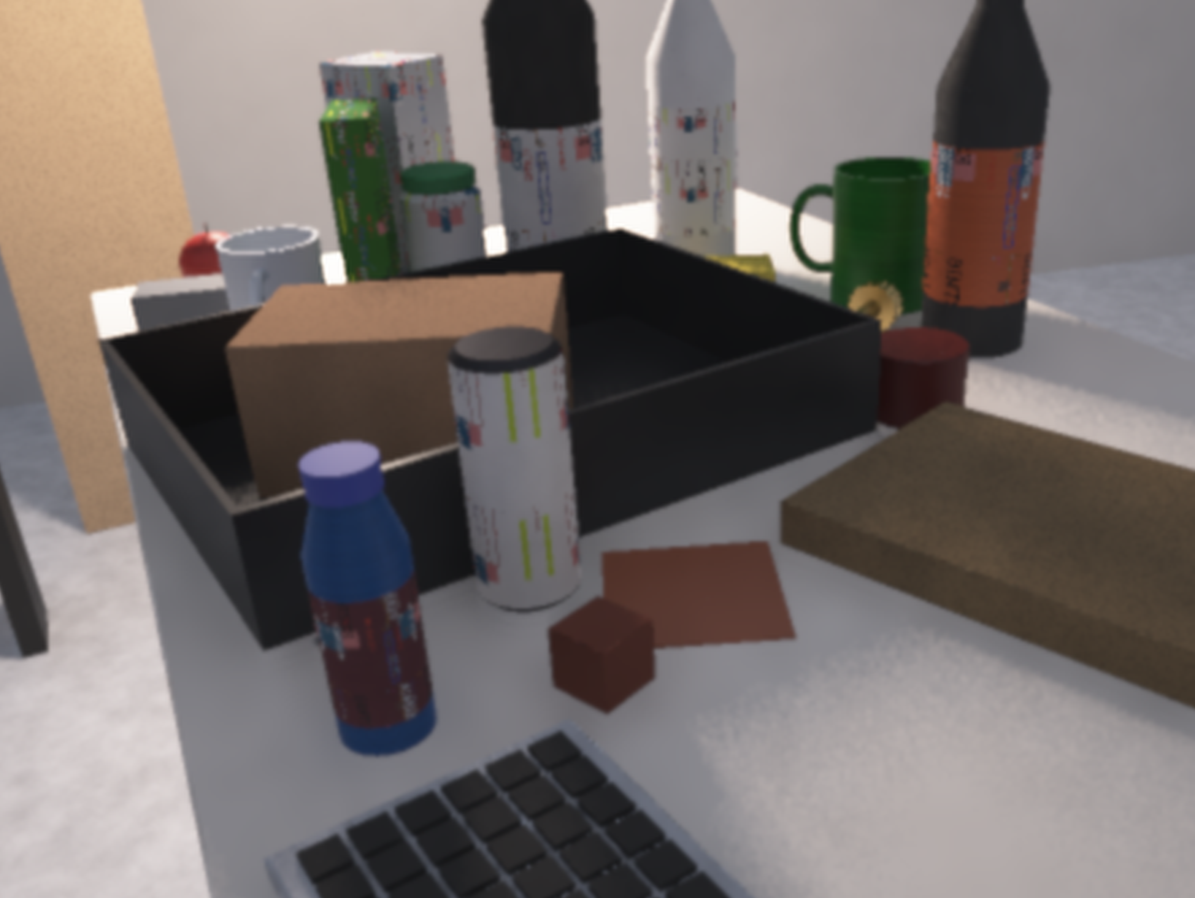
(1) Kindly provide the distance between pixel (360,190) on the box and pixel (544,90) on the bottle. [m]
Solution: 0.16 m
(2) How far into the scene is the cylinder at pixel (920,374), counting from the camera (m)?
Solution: 0.729 m
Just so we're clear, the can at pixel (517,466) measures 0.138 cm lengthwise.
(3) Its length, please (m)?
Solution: About 0.138 m, going by the photo. Is 0.138 cm a typo?
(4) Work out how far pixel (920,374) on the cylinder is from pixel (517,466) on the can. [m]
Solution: 0.304 m
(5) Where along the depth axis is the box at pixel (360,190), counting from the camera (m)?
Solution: 0.895 m
